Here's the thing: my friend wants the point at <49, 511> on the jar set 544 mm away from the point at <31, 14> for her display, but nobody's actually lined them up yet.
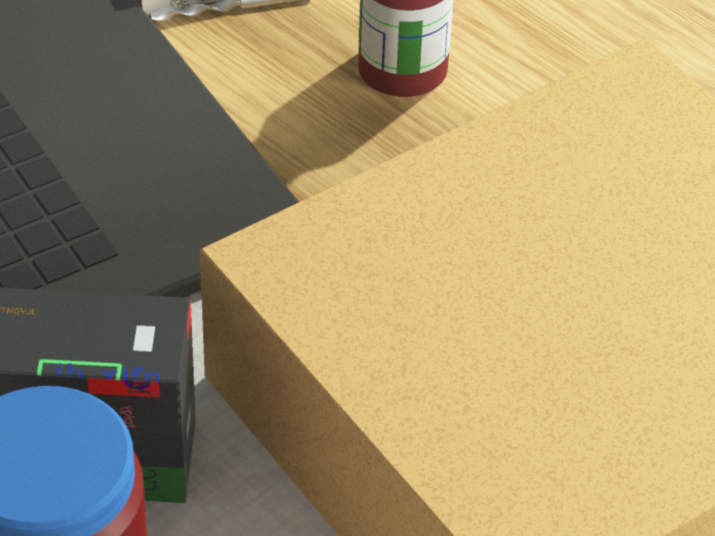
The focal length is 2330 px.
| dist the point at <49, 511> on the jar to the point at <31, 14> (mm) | 409 |
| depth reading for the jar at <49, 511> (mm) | 817 |
